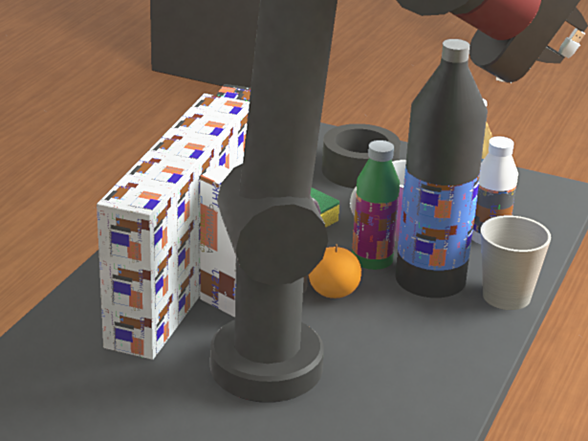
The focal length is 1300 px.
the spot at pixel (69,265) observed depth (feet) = 9
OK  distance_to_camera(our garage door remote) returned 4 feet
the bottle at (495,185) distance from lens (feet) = 5.4
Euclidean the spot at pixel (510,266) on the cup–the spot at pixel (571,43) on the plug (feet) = 1
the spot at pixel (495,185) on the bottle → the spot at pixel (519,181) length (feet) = 0.7
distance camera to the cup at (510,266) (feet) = 5
